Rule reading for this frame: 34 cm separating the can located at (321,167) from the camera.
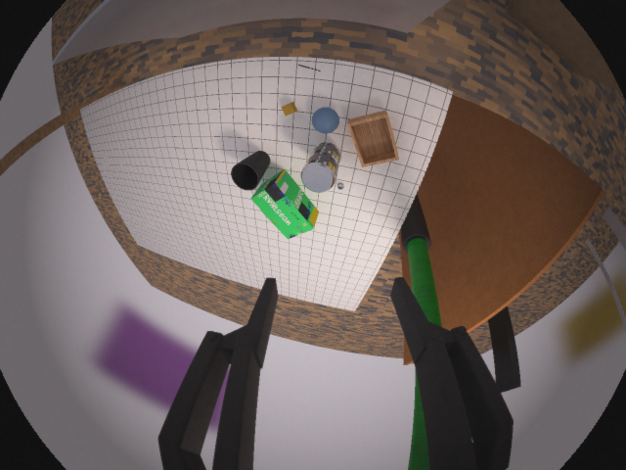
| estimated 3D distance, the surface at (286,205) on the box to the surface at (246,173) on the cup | 11.8 cm |
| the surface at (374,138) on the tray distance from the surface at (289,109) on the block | 17.8 cm |
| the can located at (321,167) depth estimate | 34 cm |
